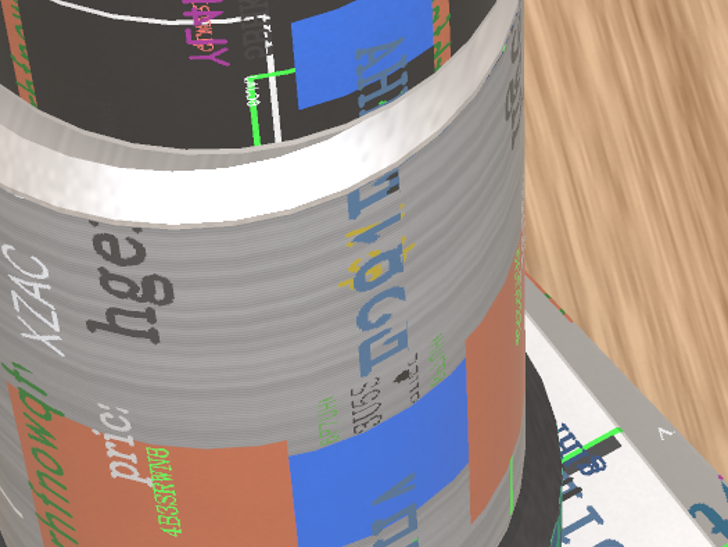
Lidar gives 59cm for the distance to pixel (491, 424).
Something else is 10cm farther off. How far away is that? 69cm
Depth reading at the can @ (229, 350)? 52.6cm
